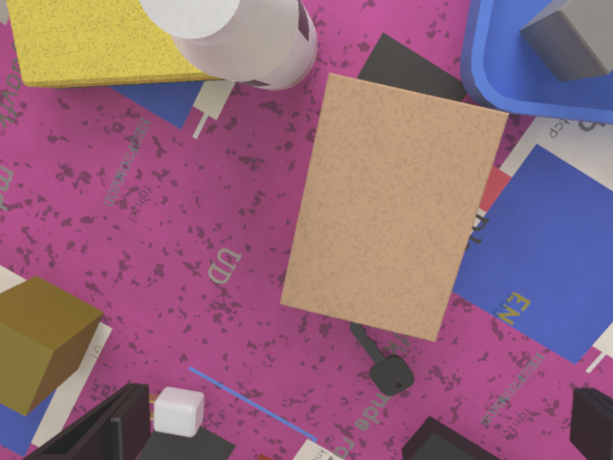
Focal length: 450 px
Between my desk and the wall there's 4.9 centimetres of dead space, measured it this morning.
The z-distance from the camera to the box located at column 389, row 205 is 20.9 centimetres.
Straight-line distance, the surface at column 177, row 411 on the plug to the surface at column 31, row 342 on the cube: 9.2 centimetres.
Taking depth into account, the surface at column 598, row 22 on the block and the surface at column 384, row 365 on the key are 20.4 centimetres apart.
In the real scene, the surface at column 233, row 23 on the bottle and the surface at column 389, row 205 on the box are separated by 11.3 centimetres, point to point.
